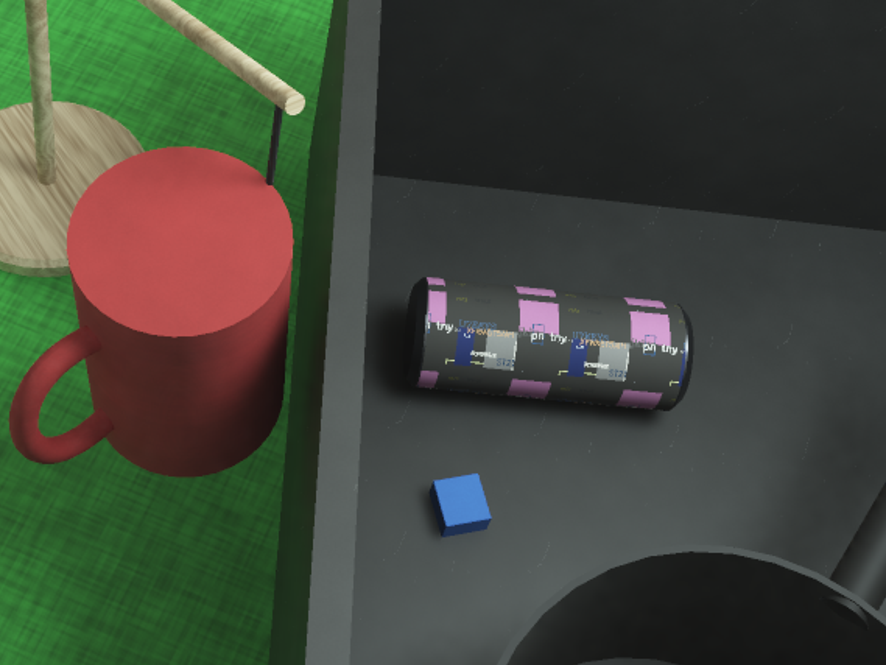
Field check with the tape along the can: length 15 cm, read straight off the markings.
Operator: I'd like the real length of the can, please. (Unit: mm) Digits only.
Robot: 150
